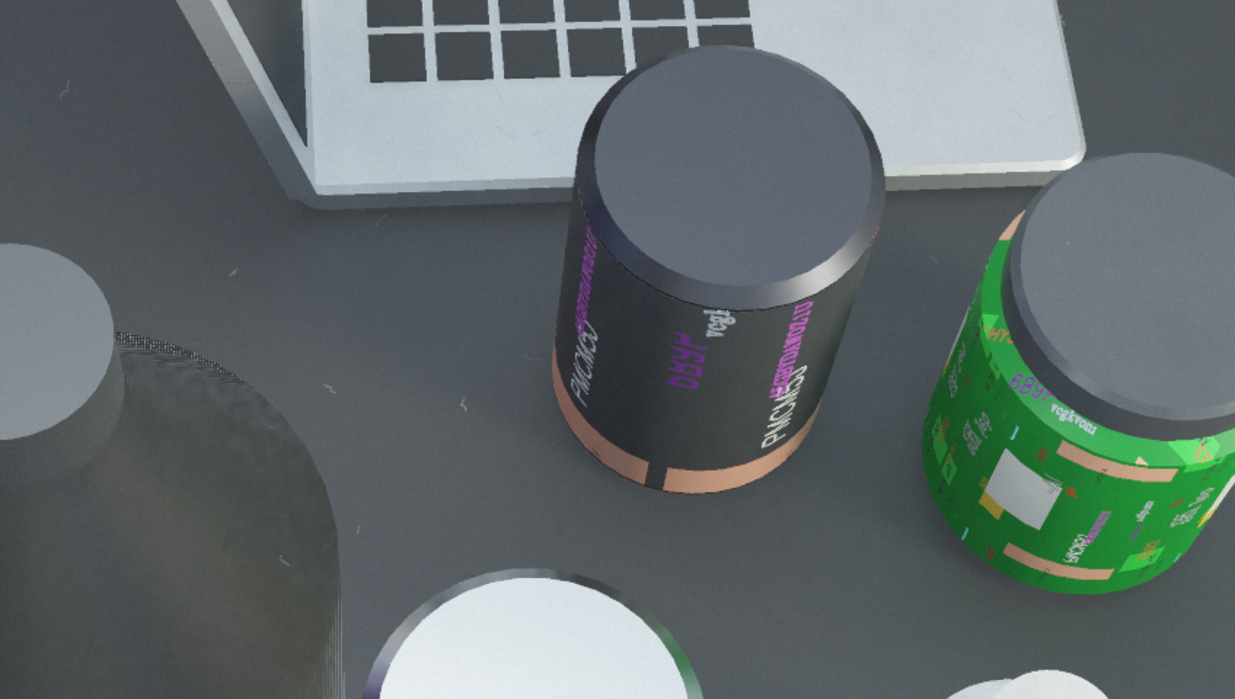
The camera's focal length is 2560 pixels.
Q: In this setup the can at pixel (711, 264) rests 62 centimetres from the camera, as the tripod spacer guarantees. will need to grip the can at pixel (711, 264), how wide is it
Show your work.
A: Distance = 62.0 cm (from the question)
Opposite edges: (566, 251), (856, 288)
Size in pixels = √((856 − 566)² + (288 − 251)²) = 292 px
Real size = distance × size in pixels ÷ focal length = 62.0 × 292 ÷ 2560 = 7.1 cm
